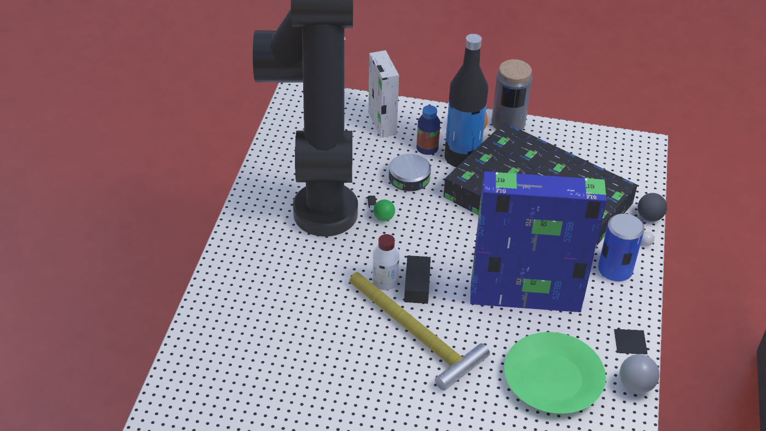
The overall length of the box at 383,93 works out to 0.18 meters.
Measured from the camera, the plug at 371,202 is 2.18 meters away.
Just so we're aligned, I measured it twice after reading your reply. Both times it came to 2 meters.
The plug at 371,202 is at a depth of 2 meters.
